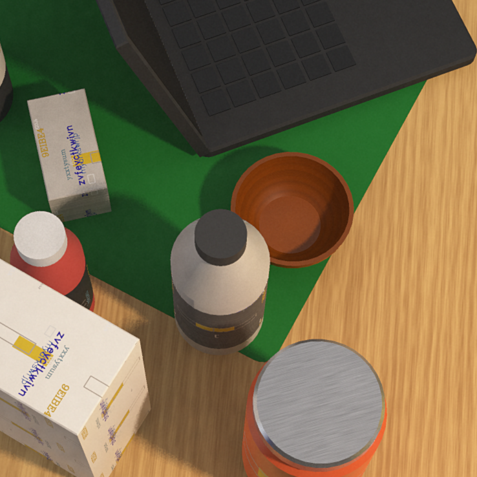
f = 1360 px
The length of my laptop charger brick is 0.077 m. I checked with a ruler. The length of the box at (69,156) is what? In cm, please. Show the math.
Distance ~ 91.8 cm
Endpoints: (56, 94), (82, 217)
Apparent size = sqrt((82 - 56)**2 + (217 - 94)**2) = 126 px
True size = distance * apparent size / focal length = 91.8 * 126 / 1360 = 8.5 cm
